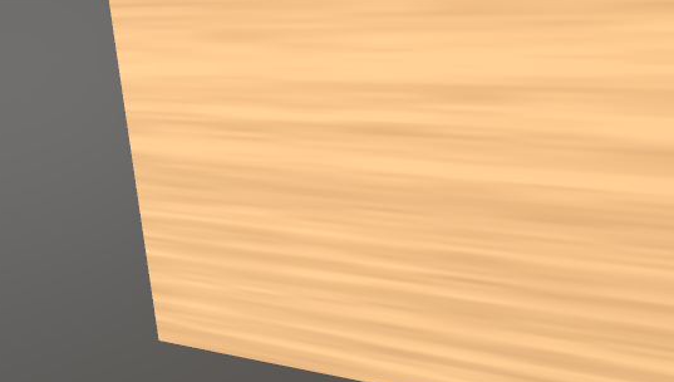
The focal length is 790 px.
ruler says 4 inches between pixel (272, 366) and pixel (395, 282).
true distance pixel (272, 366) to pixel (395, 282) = 4 inches
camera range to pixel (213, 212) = 17 inches
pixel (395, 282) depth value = 16 inches
